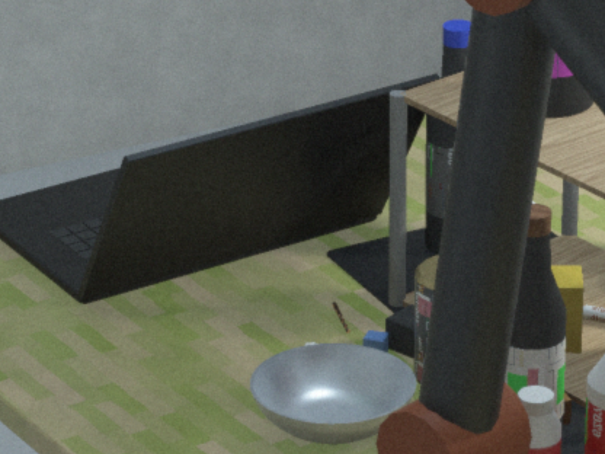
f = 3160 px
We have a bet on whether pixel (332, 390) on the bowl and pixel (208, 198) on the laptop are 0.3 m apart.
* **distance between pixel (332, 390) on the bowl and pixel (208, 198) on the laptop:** 0.25 m
